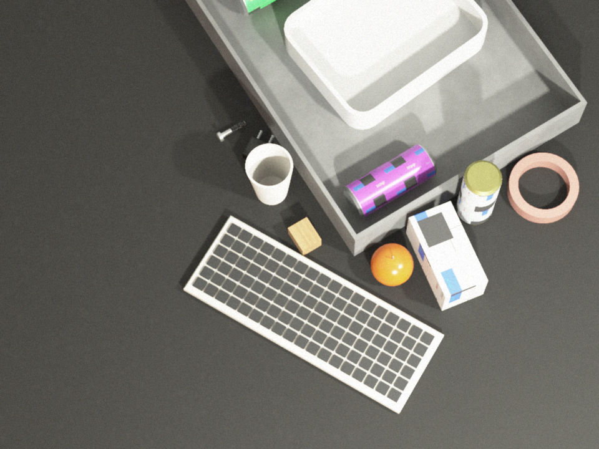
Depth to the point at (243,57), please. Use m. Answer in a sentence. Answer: The distance from the camera to the point at (243,57) is 2.2 m.
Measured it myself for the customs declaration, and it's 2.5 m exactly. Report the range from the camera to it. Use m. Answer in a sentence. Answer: Along the camera's viewing axis, the point at (243,57) is 2.5 m out.
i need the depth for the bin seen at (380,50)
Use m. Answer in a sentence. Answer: In camera coordinates, the bin seen at (380,50) has a depth of 2.5 m.
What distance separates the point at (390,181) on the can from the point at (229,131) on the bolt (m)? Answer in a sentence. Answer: Measured point to point, the point at (390,181) on the can and the point at (229,131) on the bolt are 0.3 m apart.
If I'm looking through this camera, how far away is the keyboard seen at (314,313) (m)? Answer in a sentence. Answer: The keyboard seen at (314,313) is at a depth of 2.3 m.
